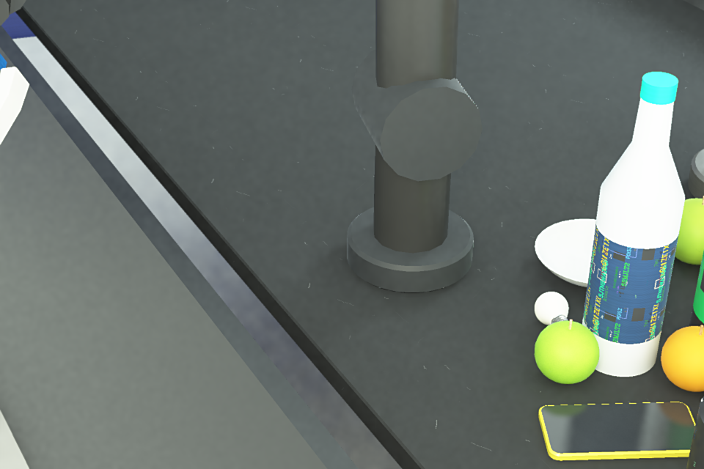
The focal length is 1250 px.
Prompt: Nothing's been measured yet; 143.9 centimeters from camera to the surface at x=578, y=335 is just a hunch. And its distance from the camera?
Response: 117.6 centimeters

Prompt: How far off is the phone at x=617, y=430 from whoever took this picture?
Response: 113.6 centimeters

